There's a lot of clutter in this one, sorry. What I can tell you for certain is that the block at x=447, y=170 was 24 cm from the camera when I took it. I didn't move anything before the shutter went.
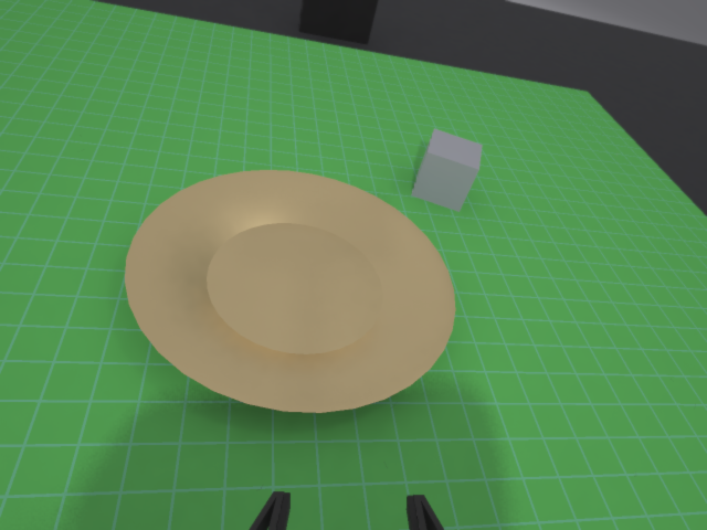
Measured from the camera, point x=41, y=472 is 12.7 cm away.
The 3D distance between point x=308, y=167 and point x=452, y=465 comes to 15.8 cm.
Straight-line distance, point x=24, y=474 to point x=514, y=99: 37.1 cm.
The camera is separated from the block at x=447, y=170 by 24 cm.
